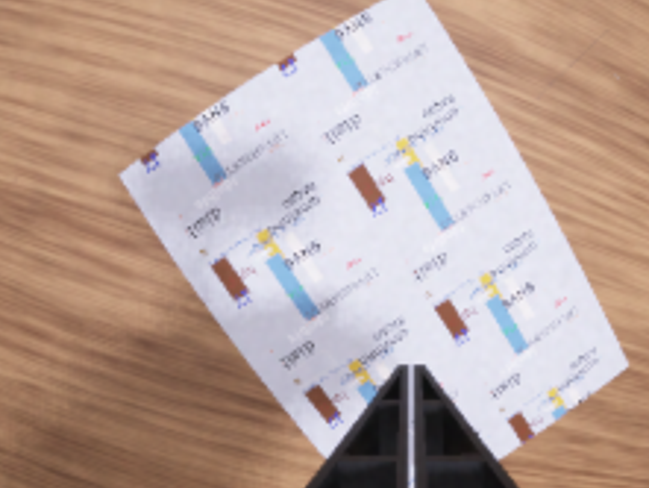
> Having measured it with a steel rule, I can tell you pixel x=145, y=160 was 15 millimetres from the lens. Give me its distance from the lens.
That 15 millimetres doesn't fit this picture. I'd estimate 315 millimetres.
